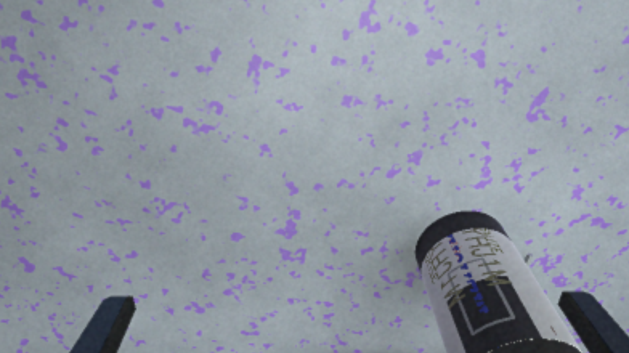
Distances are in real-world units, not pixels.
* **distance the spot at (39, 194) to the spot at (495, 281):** 0.214 metres
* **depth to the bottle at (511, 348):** 0.162 metres
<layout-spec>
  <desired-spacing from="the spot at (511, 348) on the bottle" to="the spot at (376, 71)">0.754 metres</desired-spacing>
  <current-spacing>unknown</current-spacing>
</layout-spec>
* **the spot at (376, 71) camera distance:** 0.194 metres
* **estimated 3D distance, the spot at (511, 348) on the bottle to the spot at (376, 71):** 0.119 metres
